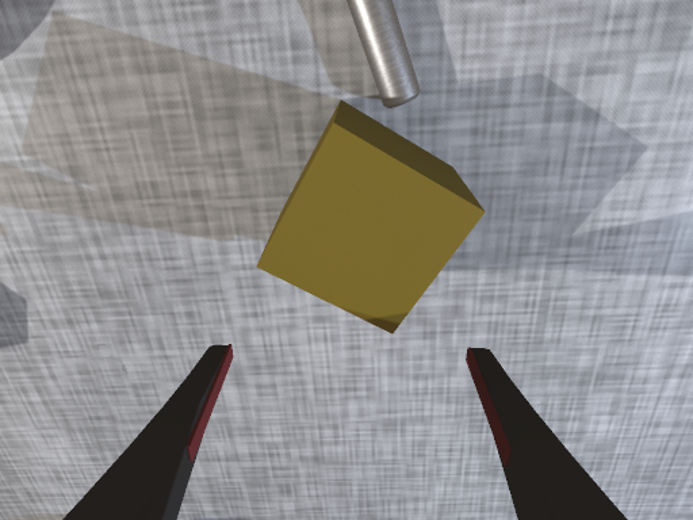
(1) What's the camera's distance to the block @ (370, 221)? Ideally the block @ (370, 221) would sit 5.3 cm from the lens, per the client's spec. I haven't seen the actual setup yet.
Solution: ~9.6 cm
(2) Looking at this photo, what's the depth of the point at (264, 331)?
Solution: ~15.5 cm
